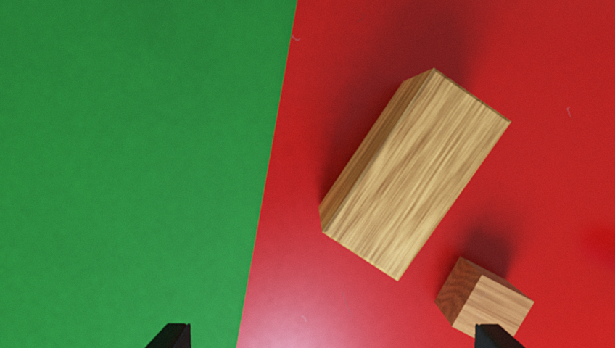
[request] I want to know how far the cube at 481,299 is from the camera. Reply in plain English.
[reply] Its depth is about 21.8 cm.
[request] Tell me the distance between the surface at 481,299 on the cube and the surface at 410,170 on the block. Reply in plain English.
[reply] Estimated: 8.8 cm.
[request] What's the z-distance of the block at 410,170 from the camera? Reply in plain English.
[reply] Close to 18.1 cm.
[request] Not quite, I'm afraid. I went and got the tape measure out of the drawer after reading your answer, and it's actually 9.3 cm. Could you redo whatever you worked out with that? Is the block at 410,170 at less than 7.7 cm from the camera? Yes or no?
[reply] no
